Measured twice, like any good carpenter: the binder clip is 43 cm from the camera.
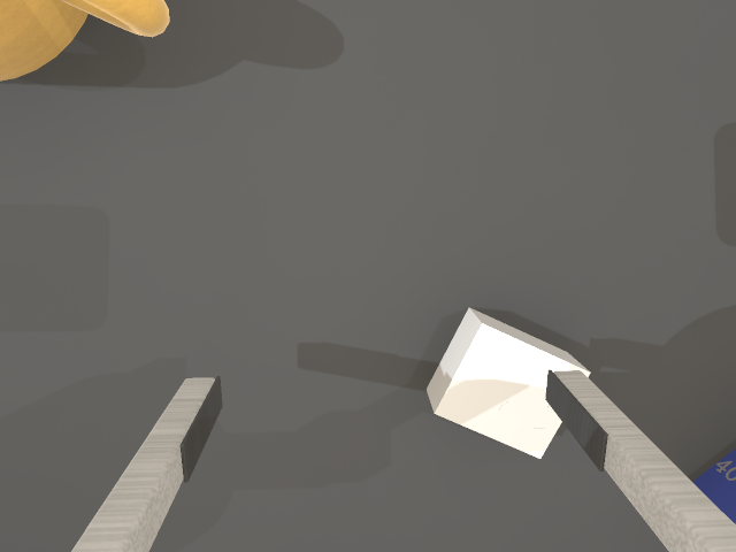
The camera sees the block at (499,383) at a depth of 16.1 cm.
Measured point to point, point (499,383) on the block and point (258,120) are 11 cm apart.
